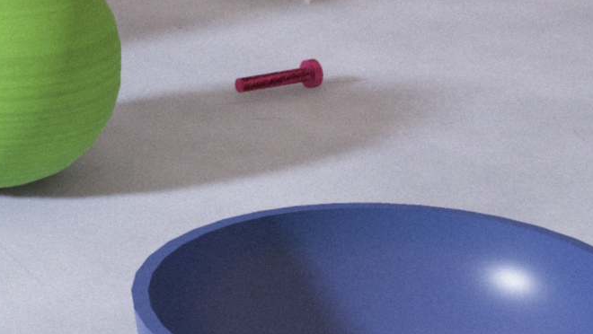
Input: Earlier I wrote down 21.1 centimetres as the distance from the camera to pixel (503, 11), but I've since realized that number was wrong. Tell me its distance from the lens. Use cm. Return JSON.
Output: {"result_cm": 72.3}
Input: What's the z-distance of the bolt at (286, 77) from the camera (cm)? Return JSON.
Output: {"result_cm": 63.7}
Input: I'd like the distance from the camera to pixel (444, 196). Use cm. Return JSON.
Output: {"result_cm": 56.9}
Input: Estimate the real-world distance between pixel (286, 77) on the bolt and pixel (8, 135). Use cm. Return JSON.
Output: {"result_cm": 11.9}
